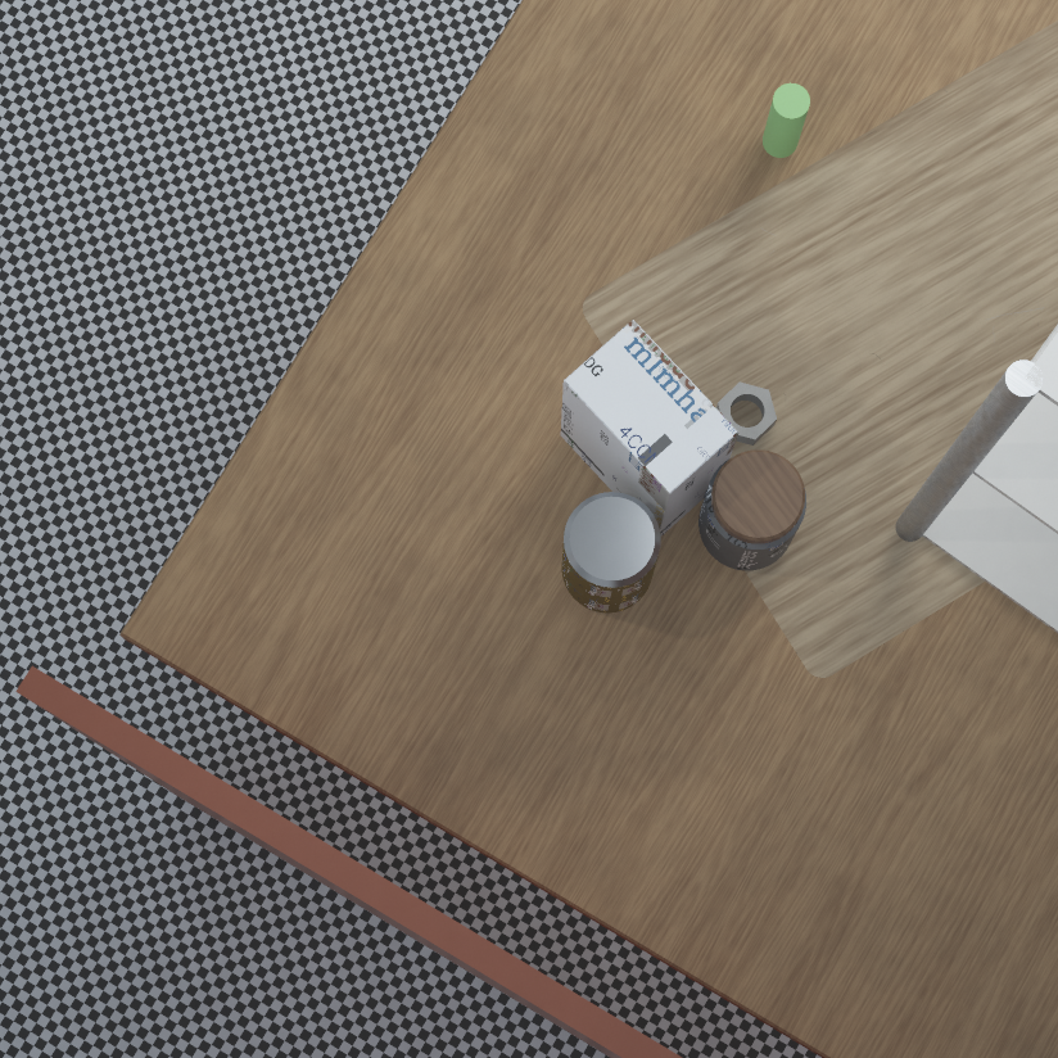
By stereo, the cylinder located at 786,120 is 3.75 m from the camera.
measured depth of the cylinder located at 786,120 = 3.75 m
